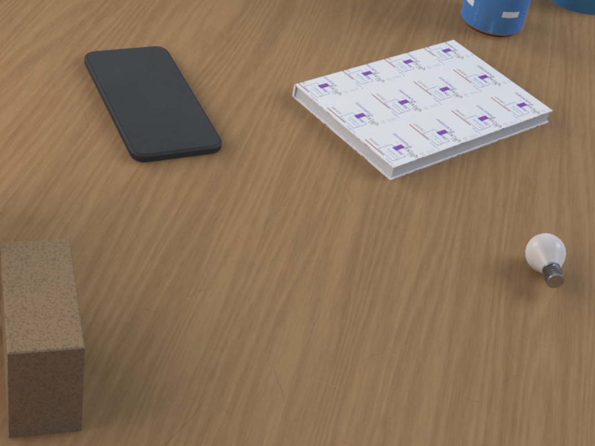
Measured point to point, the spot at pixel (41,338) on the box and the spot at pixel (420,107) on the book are 18.2 inches apart.
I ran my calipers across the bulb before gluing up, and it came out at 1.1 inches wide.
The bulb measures 1.1 inches across.
